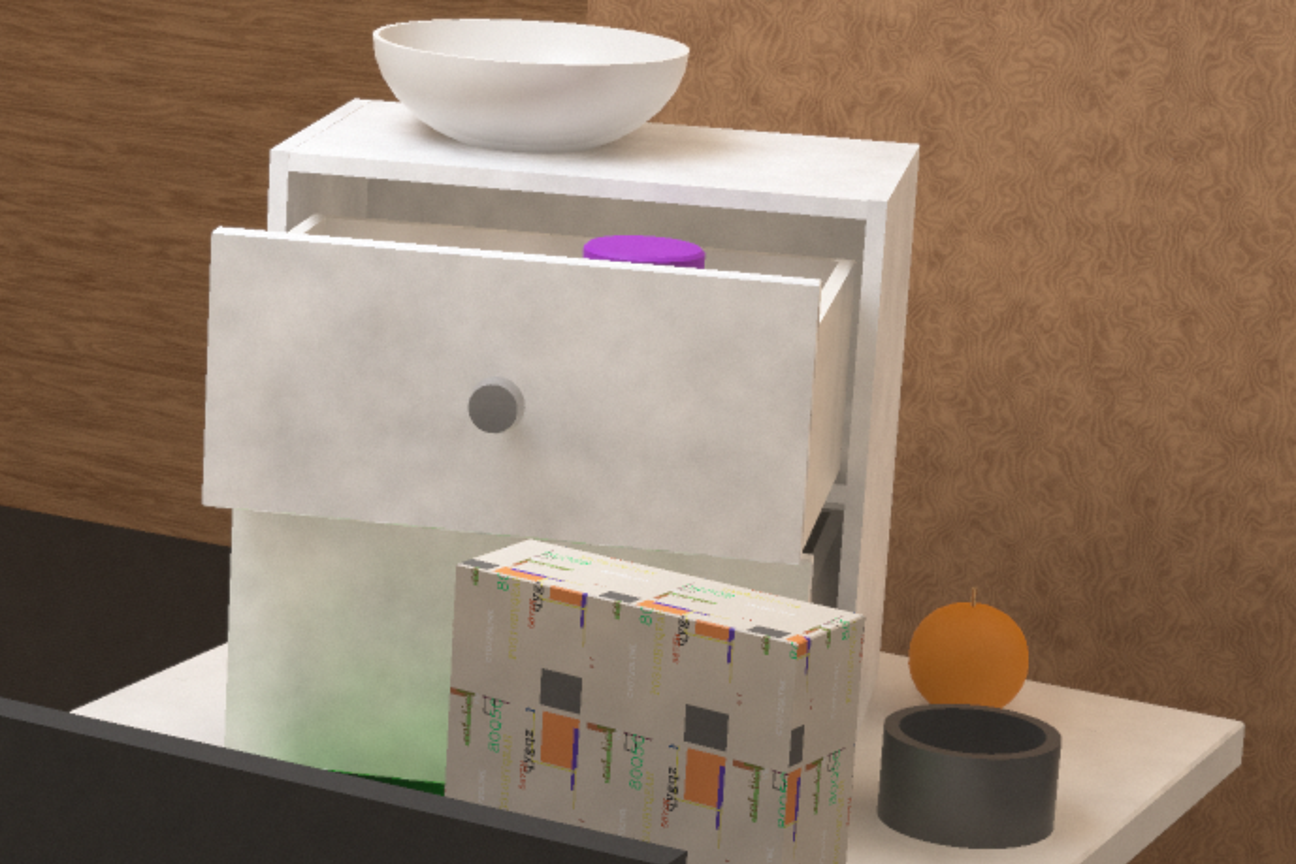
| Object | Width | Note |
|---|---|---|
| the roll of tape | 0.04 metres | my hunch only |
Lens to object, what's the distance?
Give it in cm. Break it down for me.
True size ≈ 9.1 cm
Opposite edges: (880, 768), (1058, 784)
Size in the image = √((1058 − 880)² + (784 − 768)²) = 179 px
Focal length ≈ 3810 px
Distance from the camera = focal length × true size / size in the image = 3810 × 9.1 / 179 = 193.7 cm
